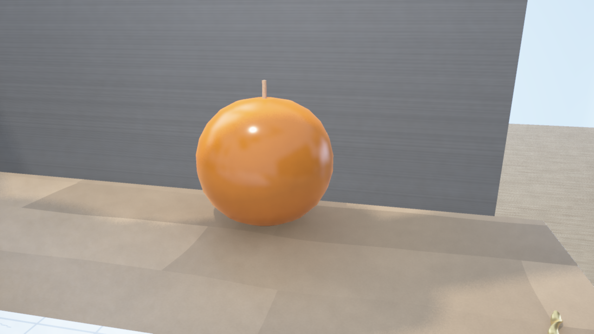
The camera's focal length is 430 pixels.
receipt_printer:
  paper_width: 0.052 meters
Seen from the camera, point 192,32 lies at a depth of 0.46 meters.
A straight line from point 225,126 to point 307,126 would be 0.04 meters long.
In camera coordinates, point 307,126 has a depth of 0.23 meters.
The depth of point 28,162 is 0.55 meters.
